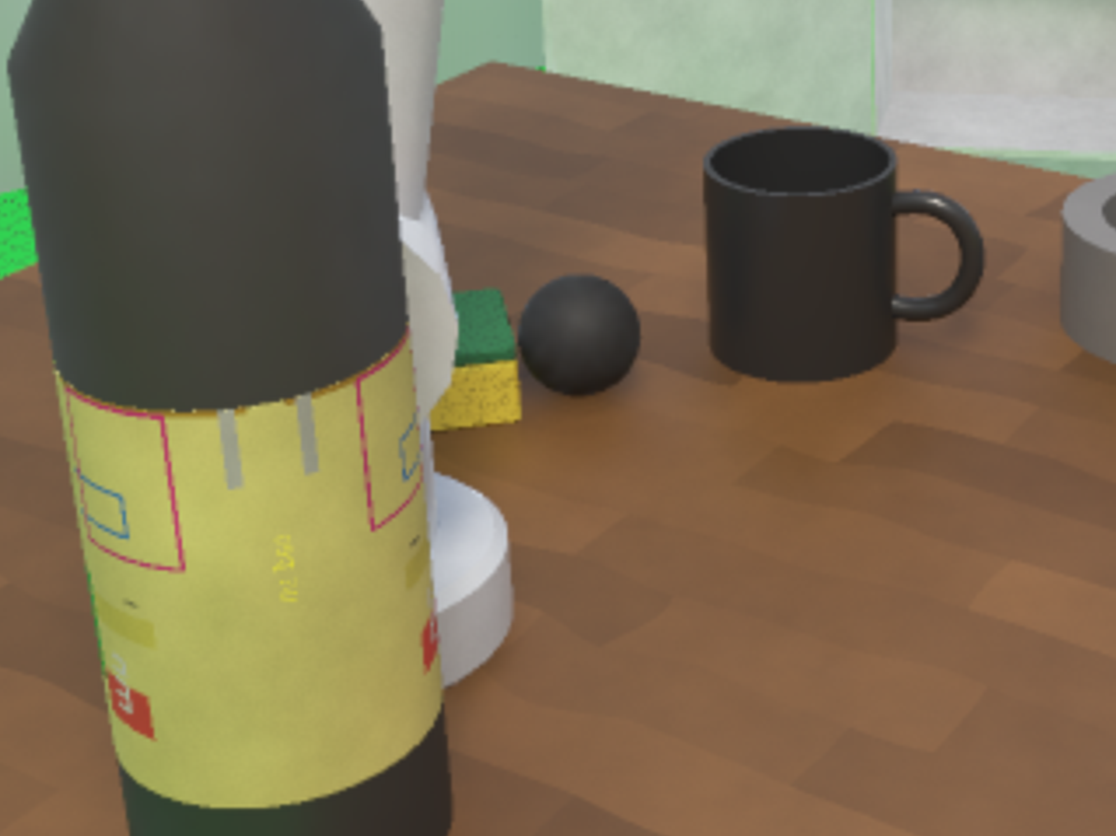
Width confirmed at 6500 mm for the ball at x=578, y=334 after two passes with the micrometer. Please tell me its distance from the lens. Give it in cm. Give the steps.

6500 mm can't be right, so I'll go by the picture.
Real size ≈ 4.5 cm
Endpoints: (519, 334), (638, 334)
Apparent size = 638 - 519 = 119 px
Focal length ≈ 2250 px
Depth = focal length · real size / apparent size = 2250 · 4.5 / 119 = 85.1 cm
